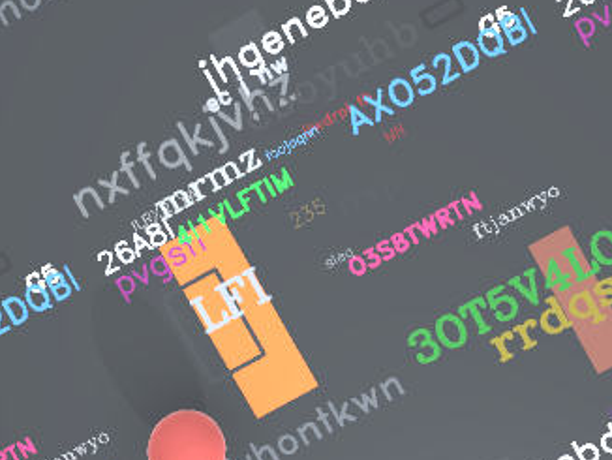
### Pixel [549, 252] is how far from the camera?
Approx. 456 millimeters

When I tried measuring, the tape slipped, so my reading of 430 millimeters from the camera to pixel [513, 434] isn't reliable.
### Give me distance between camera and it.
Approx. 470 millimeters

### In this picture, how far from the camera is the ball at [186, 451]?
Approx. 423 millimeters

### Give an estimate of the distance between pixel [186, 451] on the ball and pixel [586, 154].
Approx. 250 millimeters

